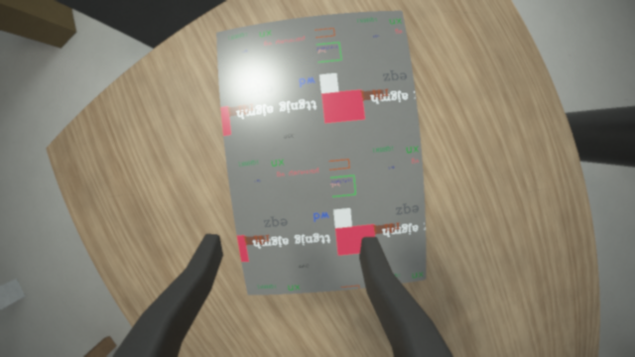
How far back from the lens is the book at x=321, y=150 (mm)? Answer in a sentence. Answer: The book at x=321, y=150 sits about 241 mm away.
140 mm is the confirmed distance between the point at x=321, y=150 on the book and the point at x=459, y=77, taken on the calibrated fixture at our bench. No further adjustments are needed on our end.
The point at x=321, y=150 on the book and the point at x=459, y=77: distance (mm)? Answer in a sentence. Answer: You said it's 140 mm.
